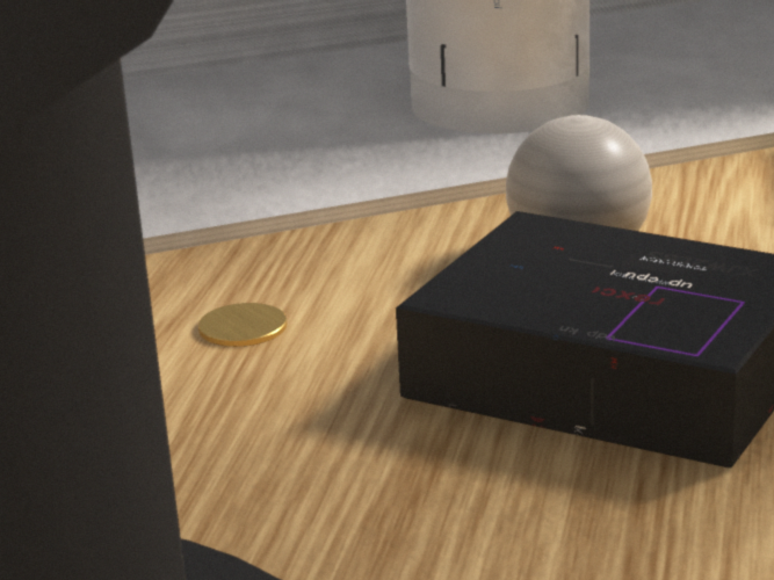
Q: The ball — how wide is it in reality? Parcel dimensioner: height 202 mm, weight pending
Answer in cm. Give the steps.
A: Distance from the camera ≈ 51.8 cm
Edge pixels: (512, 160), (650, 177)
Span in the image = sqrt((650 - 512)^2 + (177 - 160)^2) = 139 px
Focal length ≈ 1810 px
Physical span = distance from the camera * span in the image / focal length = 51.8 * 139 / 1810 = 4.0 cm
